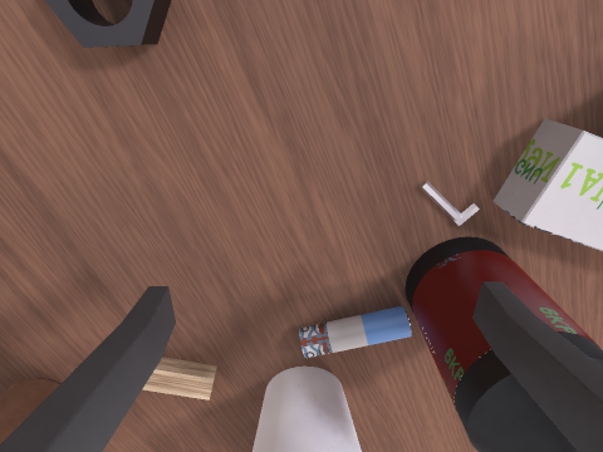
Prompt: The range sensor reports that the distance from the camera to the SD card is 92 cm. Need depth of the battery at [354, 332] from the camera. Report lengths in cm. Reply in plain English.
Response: The battery at [354, 332] has a depth from the camera of 21.7 cm.

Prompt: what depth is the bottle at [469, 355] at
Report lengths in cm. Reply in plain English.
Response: The camera is separated from the bottle at [469, 355] by 15 cm.

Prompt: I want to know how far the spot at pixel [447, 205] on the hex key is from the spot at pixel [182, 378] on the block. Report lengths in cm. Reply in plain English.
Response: The 3D distance between the spot at pixel [447, 205] on the hex key and the spot at pixel [182, 378] on the block comes to 19.2 cm.

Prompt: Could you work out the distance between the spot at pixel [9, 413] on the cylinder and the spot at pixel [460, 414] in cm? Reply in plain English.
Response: As the crow flies, the spot at pixel [9, 413] on the cylinder to the spot at pixel [460, 414] is 25.4 cm.

